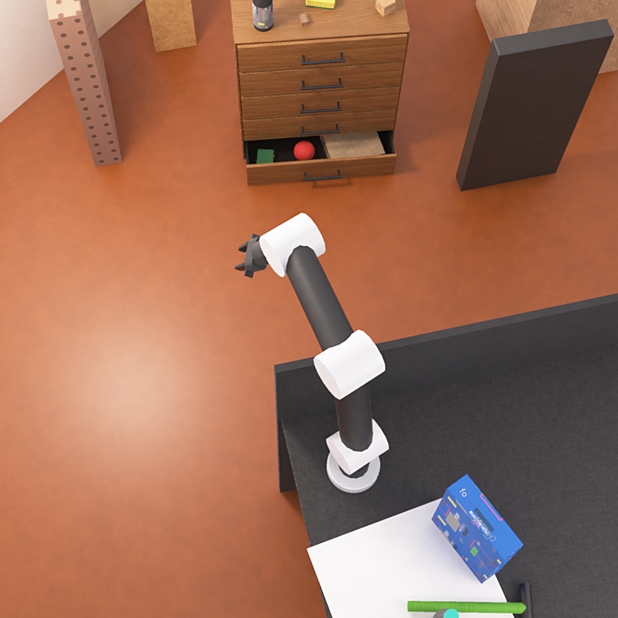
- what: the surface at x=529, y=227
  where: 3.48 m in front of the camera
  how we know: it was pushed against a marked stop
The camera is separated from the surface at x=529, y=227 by 3.48 m.
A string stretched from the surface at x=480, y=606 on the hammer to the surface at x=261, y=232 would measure 1.61 m.
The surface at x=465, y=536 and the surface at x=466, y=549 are 0.06 m apart.
